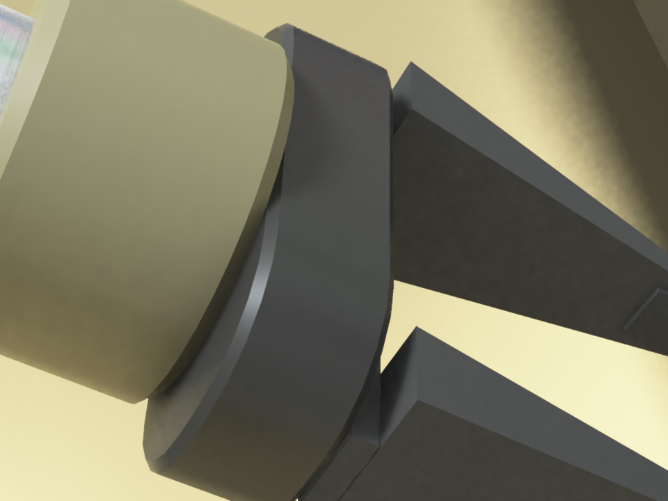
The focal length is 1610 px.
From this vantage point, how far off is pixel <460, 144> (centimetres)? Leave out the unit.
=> 32.9
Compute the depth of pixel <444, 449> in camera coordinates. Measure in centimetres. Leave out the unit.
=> 26.8
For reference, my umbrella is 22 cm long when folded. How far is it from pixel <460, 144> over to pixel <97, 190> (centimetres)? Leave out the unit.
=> 9.5
